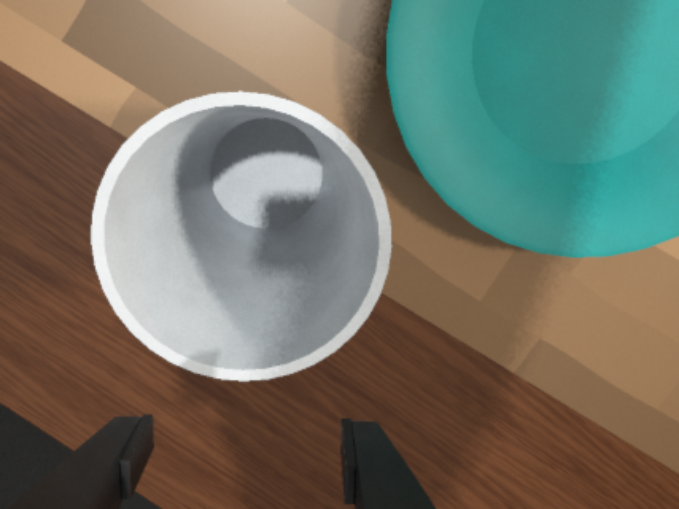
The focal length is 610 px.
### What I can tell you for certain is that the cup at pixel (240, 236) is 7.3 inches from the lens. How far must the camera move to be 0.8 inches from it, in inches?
6.5 inches

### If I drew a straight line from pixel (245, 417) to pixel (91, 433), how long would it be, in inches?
2.2 inches

